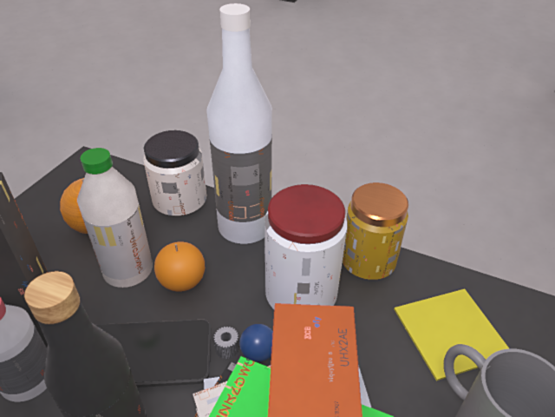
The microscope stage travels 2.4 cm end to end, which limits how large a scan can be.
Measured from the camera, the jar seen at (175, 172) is 65.9 cm away.
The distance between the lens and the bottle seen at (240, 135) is 55.9 cm.
